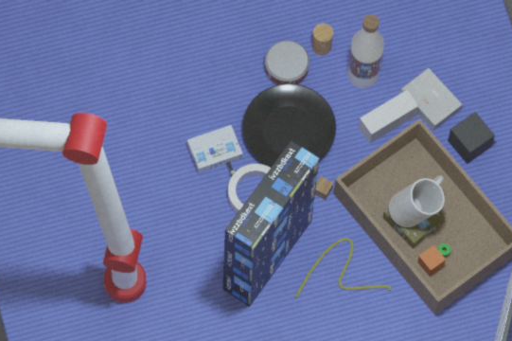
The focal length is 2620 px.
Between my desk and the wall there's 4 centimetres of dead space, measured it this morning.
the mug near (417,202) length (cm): 10
